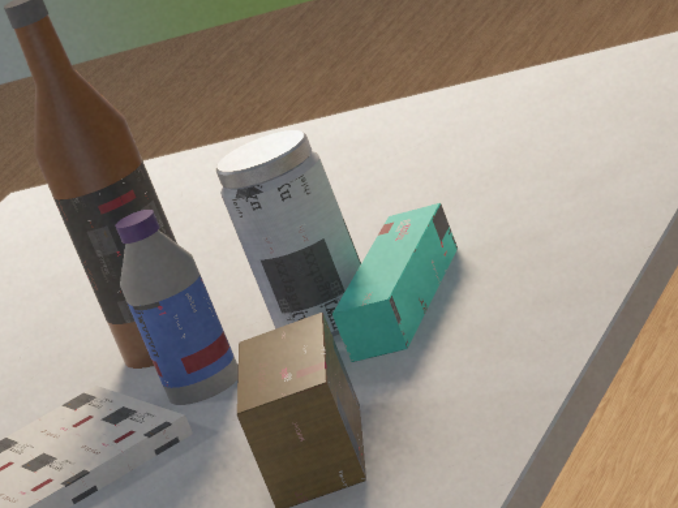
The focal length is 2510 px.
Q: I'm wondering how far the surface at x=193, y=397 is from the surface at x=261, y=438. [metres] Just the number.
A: 0.3
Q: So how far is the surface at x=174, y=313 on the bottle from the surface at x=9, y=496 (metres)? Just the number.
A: 0.2
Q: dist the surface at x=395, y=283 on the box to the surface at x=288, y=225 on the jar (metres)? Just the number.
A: 0.1
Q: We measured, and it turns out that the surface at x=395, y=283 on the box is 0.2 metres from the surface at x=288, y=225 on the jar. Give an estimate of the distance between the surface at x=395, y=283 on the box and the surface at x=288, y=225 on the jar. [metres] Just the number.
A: 0.2
